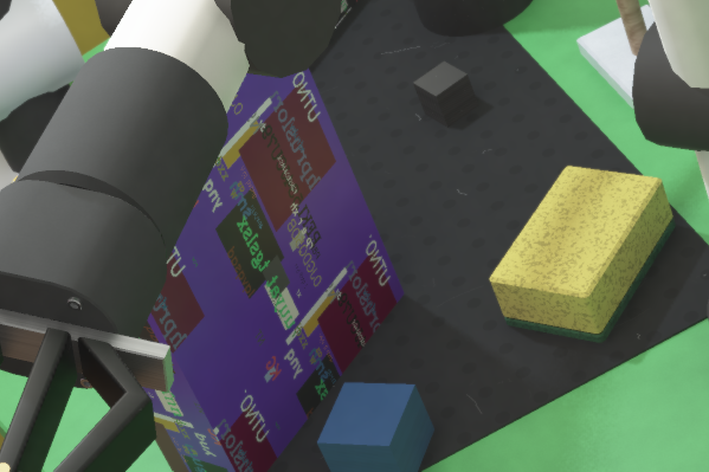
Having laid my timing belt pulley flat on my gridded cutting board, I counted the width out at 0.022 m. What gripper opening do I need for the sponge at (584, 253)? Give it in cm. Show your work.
Depth ~ 108.2 cm
Edge pixels: (530, 218), (638, 284)
Apparent span = sqrt((638 - 530)**2 + (284 - 218)**2) = 127 px
Focal length ~ 1930 px
Real span = depth * apparent span / focal length = 108.2 * 127 / 1930 = 7.1 cm
